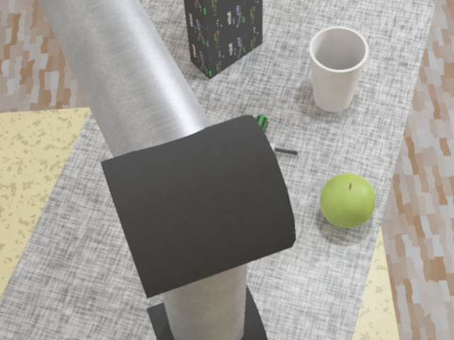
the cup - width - 0.059 meters.
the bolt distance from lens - 0.978 meters.
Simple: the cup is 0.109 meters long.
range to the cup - 1.051 meters.
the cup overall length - 0.109 meters.
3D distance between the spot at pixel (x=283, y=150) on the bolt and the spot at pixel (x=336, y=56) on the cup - 0.141 meters.
